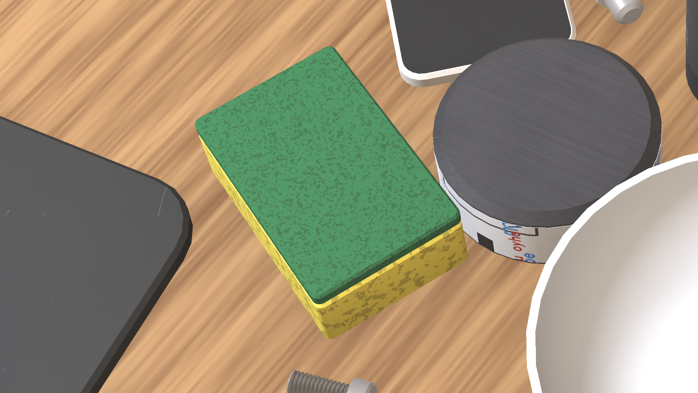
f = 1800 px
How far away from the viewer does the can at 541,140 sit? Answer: About 66.5 cm.
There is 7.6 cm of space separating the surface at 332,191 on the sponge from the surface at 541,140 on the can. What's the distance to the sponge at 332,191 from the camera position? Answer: It's 64 cm away.
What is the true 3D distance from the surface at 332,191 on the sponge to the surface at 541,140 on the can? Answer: Straight line: 7.6 cm.
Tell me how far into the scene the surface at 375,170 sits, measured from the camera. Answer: 64.2 cm from the camera.
